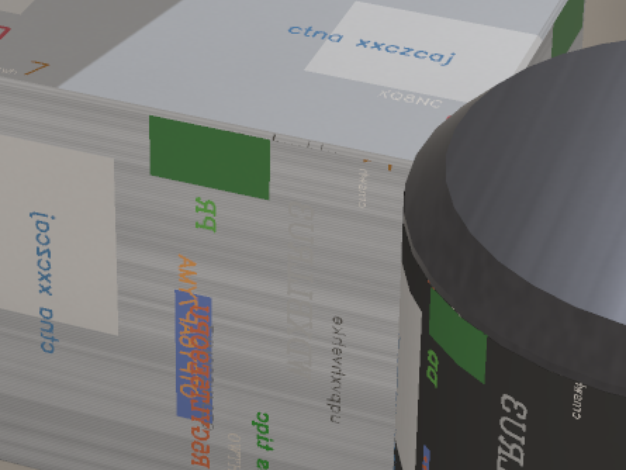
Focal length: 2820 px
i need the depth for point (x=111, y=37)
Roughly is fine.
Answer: I'd estimate 41 cm.
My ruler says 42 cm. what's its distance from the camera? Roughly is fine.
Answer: It's 42 cm, as stated.
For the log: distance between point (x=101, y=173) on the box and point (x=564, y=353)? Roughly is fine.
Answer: 15 cm
